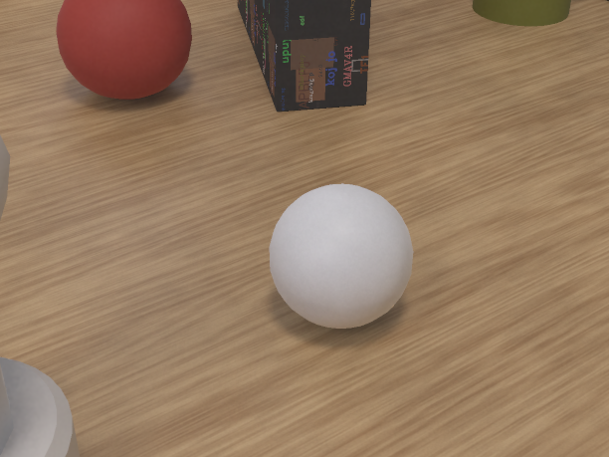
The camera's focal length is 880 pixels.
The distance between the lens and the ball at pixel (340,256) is 321 millimeters.
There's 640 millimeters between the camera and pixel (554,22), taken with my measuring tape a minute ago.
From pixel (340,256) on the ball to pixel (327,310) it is 22 millimeters.
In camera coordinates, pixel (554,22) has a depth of 640 millimeters.
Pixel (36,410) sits 267 millimeters from the camera.
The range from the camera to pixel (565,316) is 361 millimeters.
